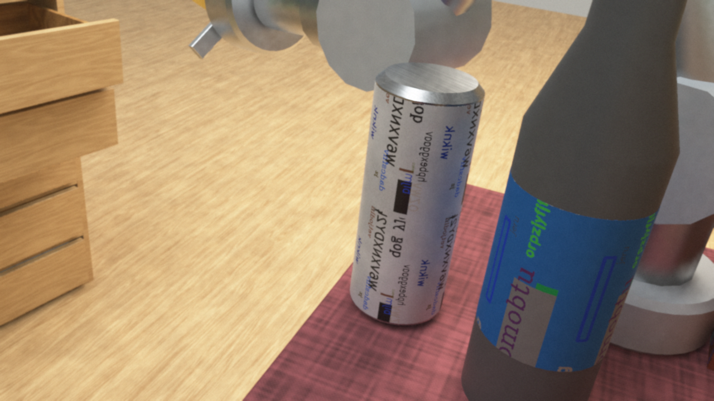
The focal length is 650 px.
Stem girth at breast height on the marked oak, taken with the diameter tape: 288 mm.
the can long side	138 mm
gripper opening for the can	51 mm
